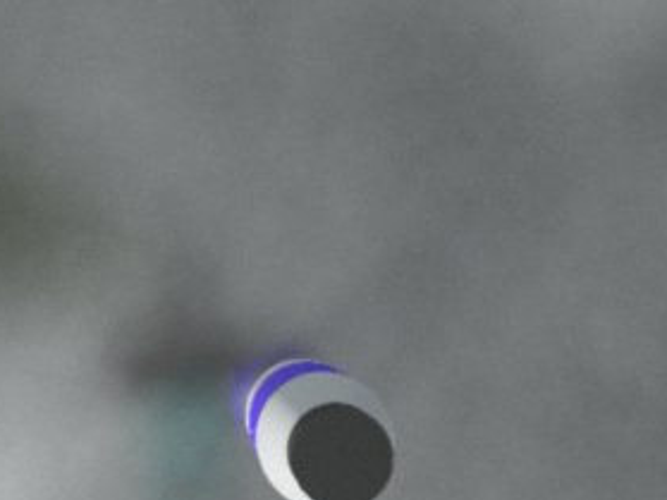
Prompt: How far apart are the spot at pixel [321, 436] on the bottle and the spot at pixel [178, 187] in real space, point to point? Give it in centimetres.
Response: 13.1

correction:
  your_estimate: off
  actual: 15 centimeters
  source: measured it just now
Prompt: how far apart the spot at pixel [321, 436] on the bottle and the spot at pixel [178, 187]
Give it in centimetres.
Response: 15

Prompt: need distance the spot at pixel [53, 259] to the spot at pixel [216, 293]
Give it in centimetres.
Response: 7.4

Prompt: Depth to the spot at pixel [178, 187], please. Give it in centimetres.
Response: 38.6

